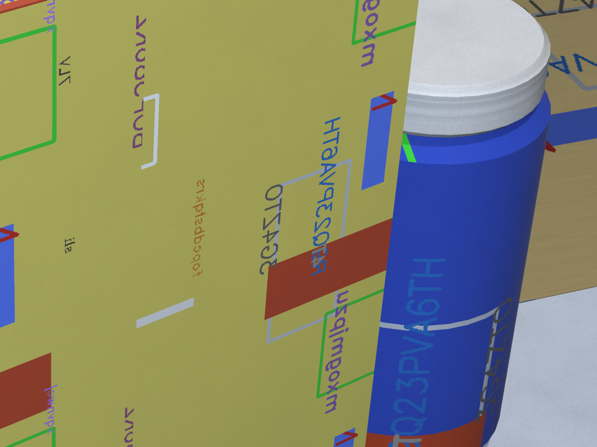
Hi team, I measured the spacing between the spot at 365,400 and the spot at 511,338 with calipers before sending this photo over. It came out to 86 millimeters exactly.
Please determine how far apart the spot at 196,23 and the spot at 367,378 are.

approximately 126 millimeters

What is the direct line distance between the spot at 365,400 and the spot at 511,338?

86 millimeters

